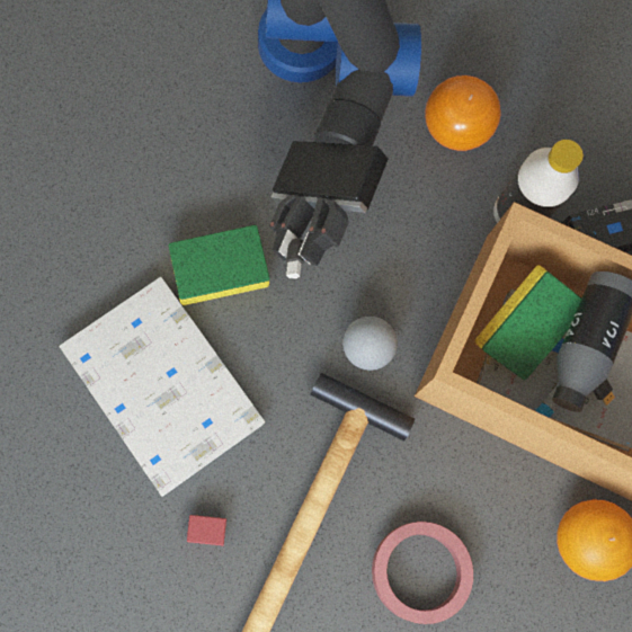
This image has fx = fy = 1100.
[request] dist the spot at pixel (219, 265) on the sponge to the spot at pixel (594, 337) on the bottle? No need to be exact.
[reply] Looks like 39 centimetres.
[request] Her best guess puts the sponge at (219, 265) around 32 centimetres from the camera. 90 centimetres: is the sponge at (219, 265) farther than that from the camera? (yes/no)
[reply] yes
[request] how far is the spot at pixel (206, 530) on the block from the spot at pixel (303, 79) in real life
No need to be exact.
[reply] That's roughly 52 centimetres.
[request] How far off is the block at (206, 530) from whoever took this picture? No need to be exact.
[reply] The camera is 113 centimetres from the block at (206, 530).
